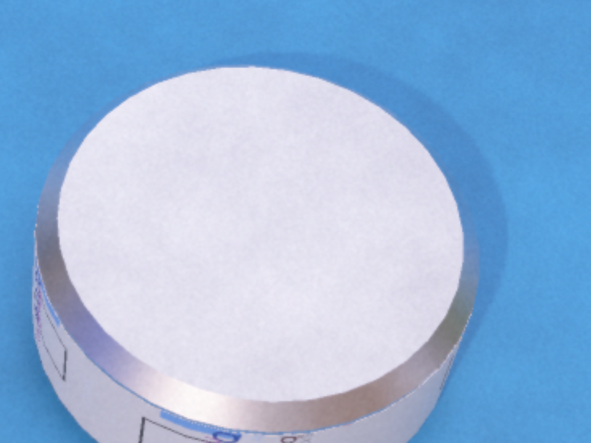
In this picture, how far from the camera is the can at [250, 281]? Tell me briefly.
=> It's 36 cm away.
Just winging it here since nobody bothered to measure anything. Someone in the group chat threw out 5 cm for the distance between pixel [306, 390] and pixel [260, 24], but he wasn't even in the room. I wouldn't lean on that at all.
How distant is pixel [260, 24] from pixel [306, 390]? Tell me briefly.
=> Looks like 12 cm.
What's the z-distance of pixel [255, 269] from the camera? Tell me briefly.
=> The camera is 36 cm from pixel [255, 269].
